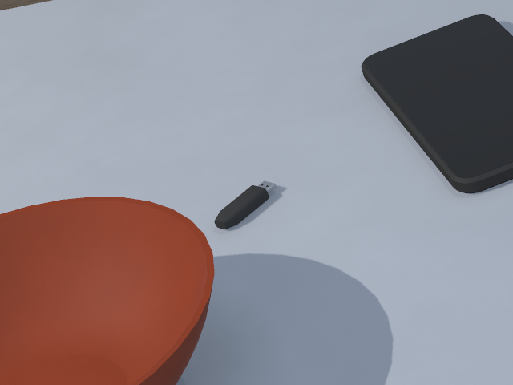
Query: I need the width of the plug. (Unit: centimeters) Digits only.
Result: 1
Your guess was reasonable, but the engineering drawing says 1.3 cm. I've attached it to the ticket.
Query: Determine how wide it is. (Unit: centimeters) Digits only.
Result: 1.3
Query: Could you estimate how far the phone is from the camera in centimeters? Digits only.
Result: 109
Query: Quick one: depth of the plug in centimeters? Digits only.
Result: 105.7
